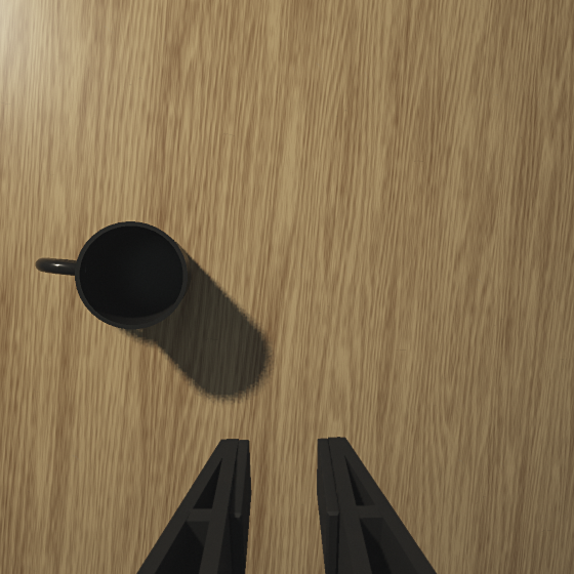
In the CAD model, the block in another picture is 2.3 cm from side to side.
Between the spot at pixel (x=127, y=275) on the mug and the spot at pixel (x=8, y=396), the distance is 14.2 cm.
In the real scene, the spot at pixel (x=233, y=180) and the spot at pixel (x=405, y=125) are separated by 17.5 cm, point to point.
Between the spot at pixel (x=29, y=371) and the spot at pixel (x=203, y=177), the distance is 22.4 cm.
